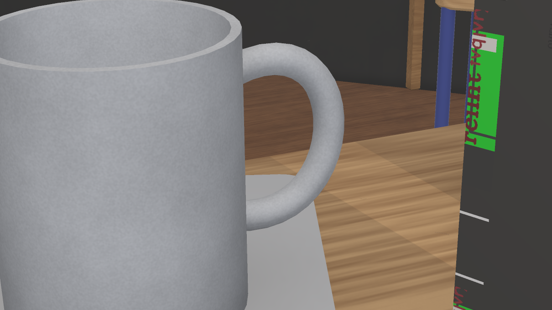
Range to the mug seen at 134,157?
It's 0.254 m away.
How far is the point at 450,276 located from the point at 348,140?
It's about 2.102 m.
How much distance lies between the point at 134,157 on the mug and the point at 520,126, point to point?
I get 0.114 m.
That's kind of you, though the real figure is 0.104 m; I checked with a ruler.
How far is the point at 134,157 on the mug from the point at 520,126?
Using the given value, 0.104 m.
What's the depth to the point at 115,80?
0.224 m from the camera.
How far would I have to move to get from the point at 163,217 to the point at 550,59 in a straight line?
It comes to 0.117 m.
